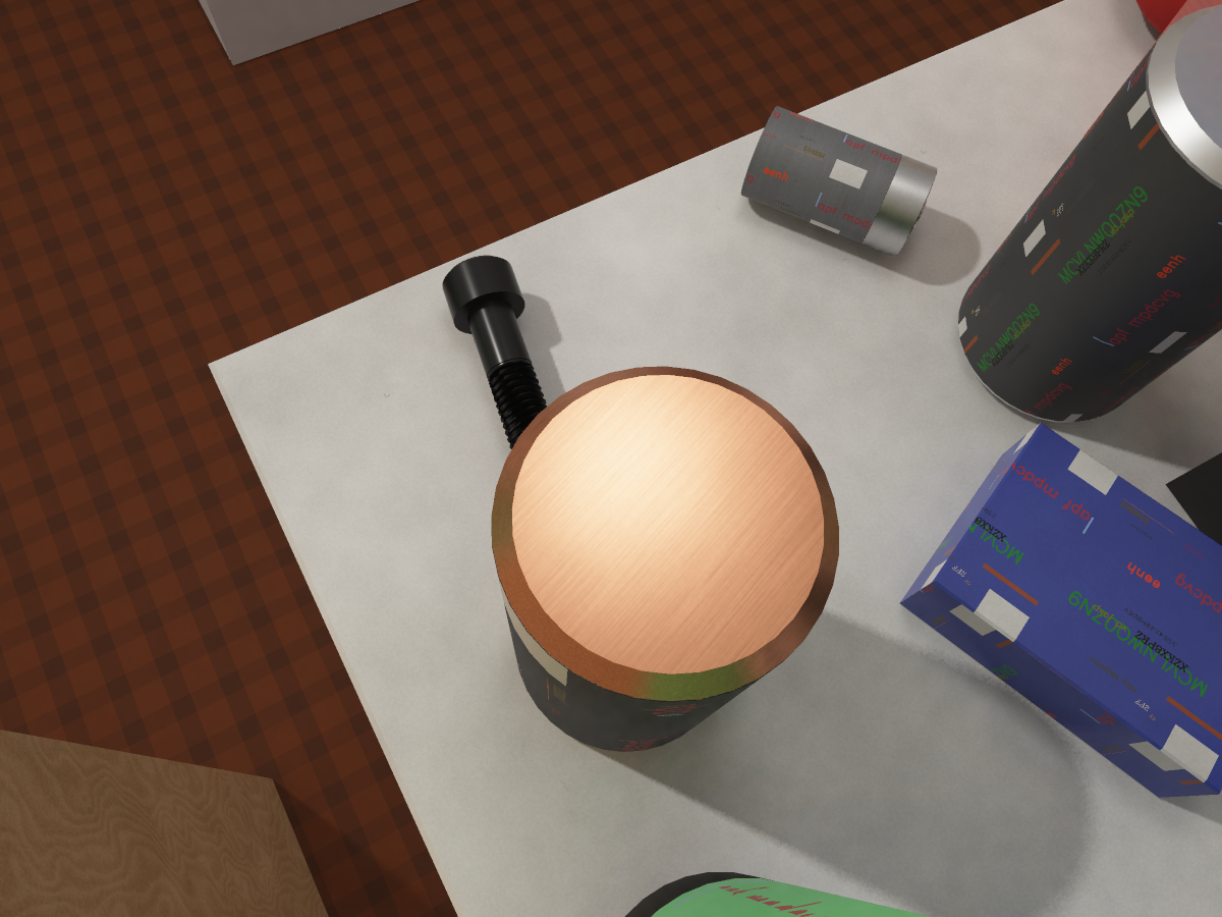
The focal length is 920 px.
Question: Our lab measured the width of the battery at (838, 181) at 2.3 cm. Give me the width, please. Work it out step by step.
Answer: Real size ≈ 2.3 cm (given)
Answer: 2.3 cm
